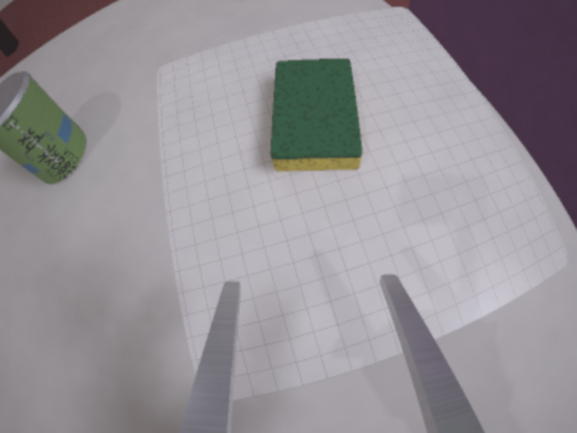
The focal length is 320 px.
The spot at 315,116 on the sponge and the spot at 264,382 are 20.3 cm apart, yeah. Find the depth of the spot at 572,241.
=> about 20.9 cm
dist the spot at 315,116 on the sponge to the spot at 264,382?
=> 20.3 cm
